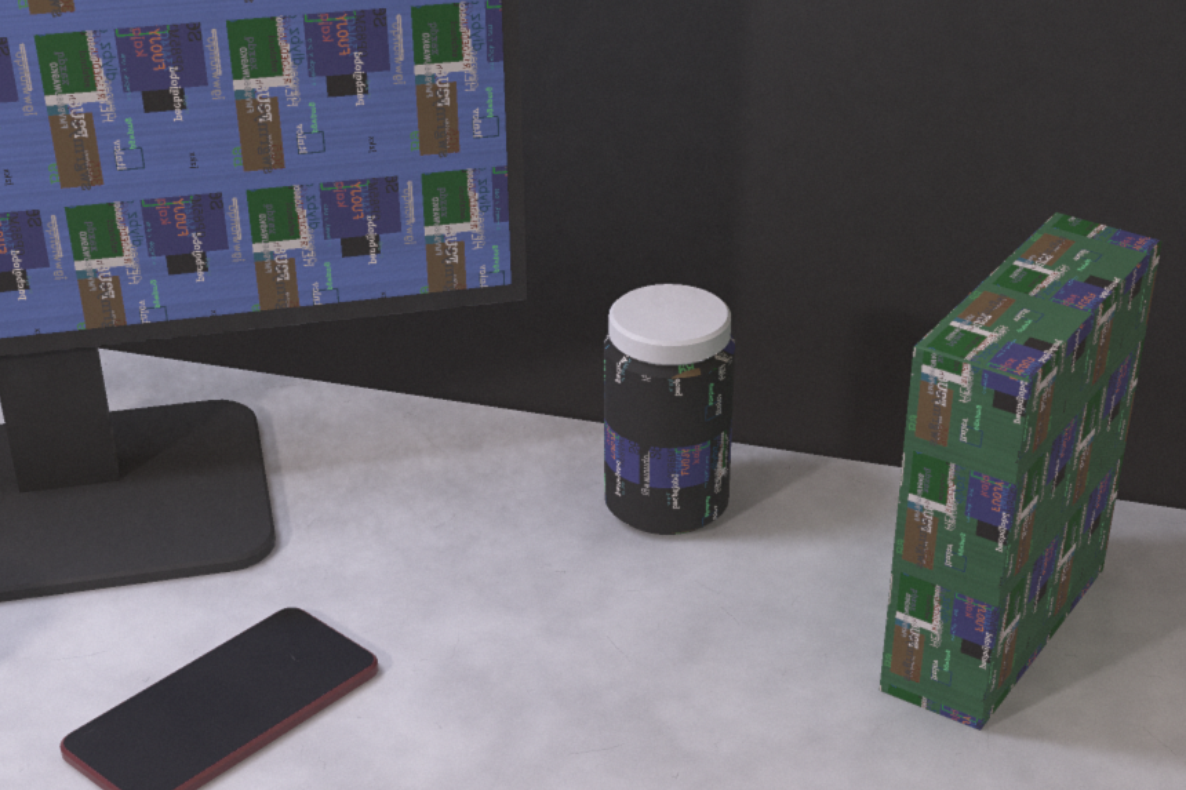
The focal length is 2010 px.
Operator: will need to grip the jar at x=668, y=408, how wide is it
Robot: Close to 0.069 metres.
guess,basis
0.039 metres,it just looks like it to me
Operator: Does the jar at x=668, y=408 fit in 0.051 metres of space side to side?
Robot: No.
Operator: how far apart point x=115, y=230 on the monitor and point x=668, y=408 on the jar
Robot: About 0.305 metres, straight-line.
